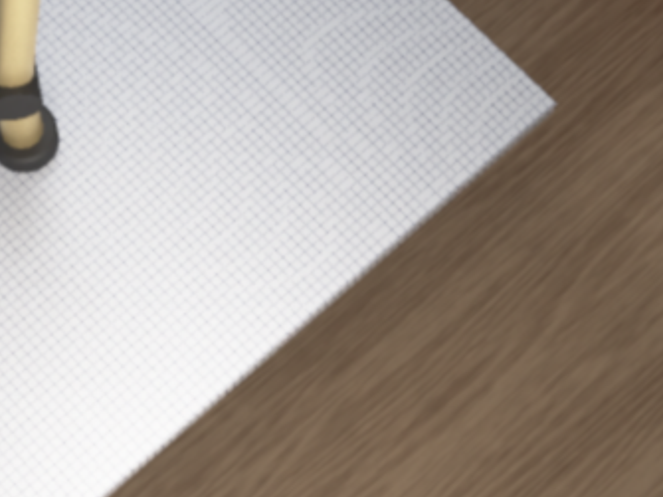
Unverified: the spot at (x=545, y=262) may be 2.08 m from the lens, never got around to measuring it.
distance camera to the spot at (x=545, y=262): 2.78 m
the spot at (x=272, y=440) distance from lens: 2.65 m
